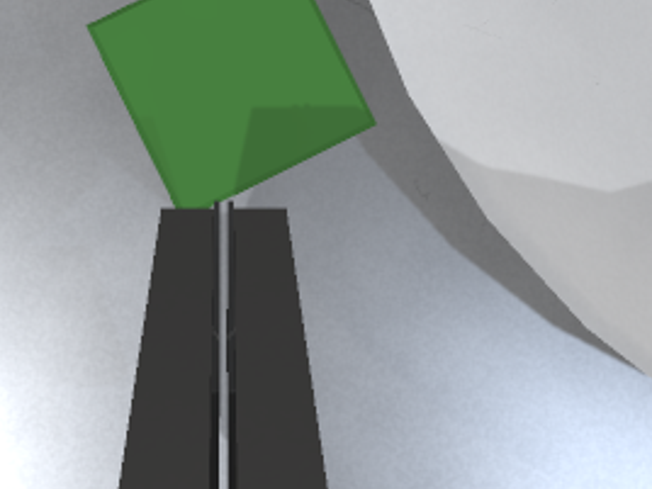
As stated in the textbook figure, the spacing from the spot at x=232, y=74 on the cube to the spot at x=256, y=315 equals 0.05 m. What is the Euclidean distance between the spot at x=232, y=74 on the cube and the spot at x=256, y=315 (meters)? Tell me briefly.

Straight line: 0.05 m.

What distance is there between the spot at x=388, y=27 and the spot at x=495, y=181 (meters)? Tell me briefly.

It comes to 0.03 m.

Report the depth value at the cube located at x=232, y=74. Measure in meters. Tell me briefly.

0.14 m from the camera.

